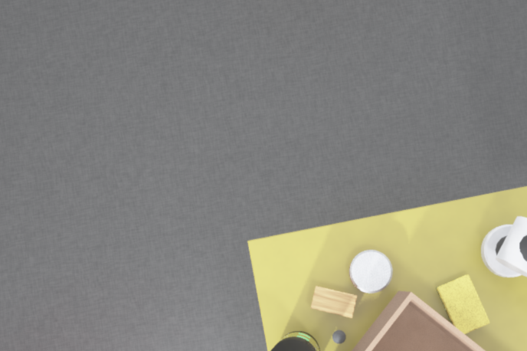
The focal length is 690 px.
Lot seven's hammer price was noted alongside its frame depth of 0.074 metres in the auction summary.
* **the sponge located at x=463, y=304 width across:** 0.07 metres
